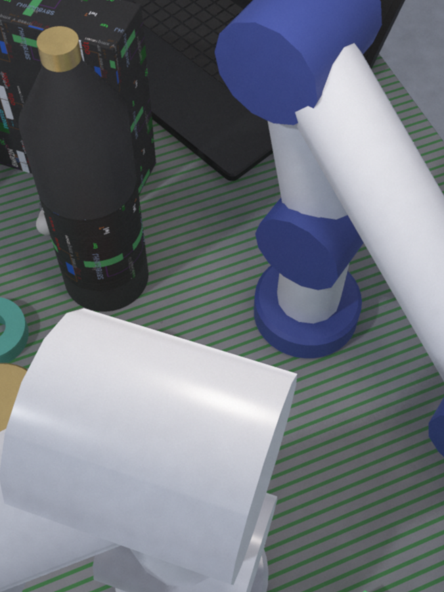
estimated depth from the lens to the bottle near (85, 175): 65.6 cm
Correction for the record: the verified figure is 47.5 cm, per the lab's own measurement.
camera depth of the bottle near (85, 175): 47.5 cm
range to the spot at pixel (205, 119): 69.4 cm
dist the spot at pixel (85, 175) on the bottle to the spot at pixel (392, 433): 26.6 cm
